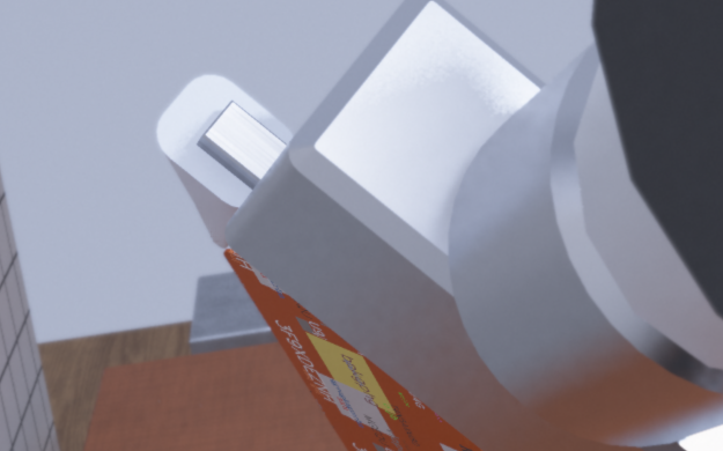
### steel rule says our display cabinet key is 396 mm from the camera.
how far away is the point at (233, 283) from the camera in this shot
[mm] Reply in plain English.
The point at (233, 283) has a depth from the camera of 2882 mm.

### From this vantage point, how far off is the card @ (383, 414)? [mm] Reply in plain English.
The camera depth at the card @ (383, 414) is 383 mm.

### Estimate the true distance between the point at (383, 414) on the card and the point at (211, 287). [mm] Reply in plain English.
As the crow flies, the point at (383, 414) on the card to the point at (211, 287) is 2511 mm.

